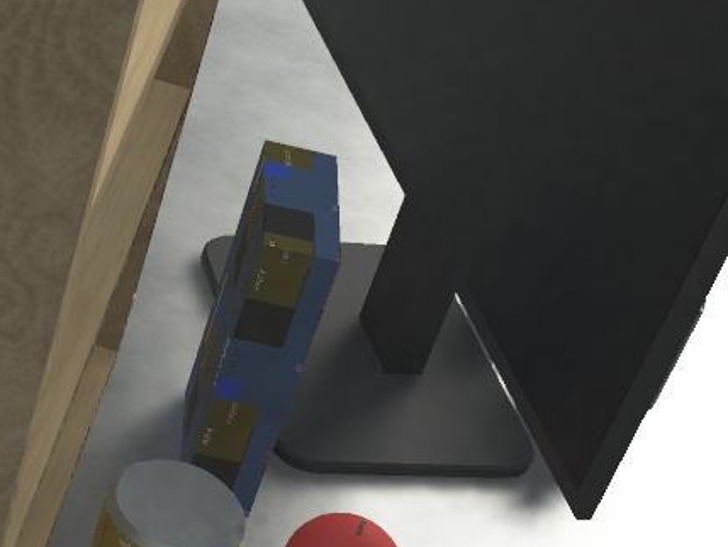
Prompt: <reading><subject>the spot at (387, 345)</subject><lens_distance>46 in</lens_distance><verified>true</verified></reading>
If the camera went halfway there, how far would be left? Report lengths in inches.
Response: 23 in

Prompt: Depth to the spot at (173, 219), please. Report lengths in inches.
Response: approximately 49.4 in

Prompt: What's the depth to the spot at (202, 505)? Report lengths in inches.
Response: approximately 33.7 in

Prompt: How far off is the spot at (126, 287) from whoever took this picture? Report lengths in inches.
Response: approximately 42.3 in

